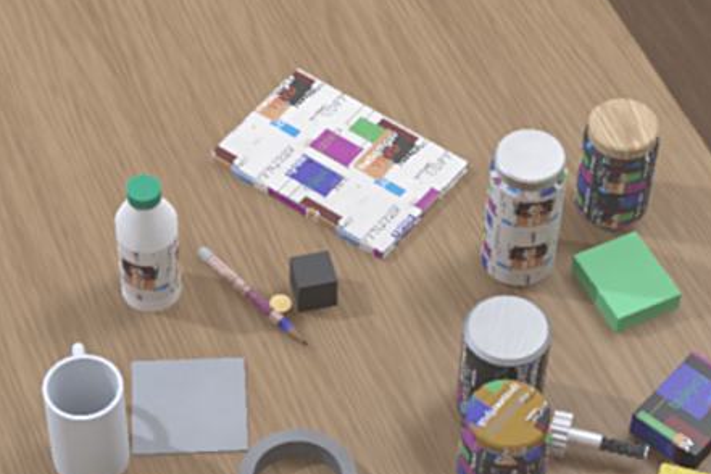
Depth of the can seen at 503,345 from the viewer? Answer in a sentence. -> I'd say 1.92 m.
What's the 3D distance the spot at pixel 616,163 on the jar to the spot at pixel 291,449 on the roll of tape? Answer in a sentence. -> That's roughly 0.39 m.
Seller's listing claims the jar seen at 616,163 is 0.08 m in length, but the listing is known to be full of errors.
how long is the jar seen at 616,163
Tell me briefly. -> Somewhere around 0.12 m.
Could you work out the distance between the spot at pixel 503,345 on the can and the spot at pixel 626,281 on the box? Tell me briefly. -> Around 0.21 m, point to point.
